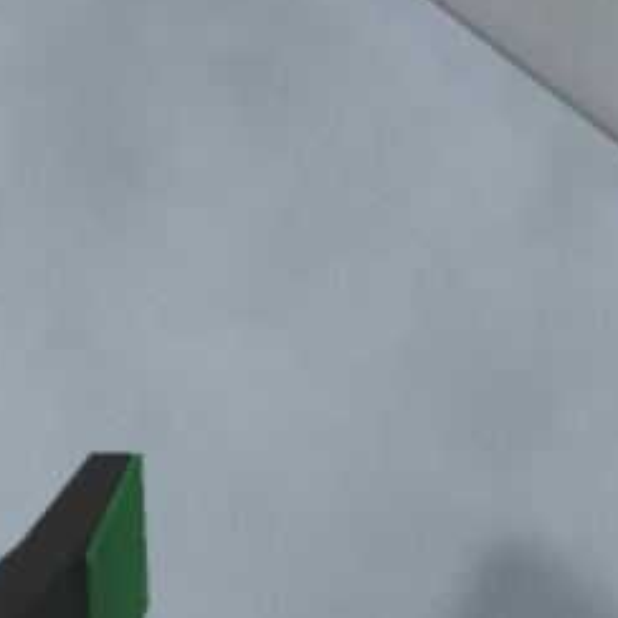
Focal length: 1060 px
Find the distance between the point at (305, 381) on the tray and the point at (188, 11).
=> About 77 millimeters.
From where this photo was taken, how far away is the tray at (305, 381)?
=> About 189 millimeters.
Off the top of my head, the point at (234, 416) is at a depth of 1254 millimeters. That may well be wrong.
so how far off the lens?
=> About 188 millimeters.
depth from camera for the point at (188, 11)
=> About 206 millimeters.
